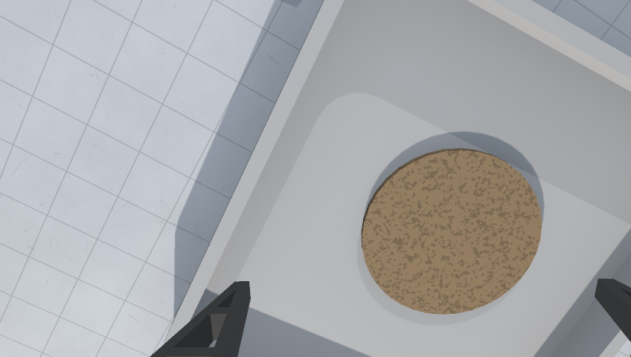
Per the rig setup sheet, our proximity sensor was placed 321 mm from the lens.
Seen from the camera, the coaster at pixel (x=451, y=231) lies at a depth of 232 mm.
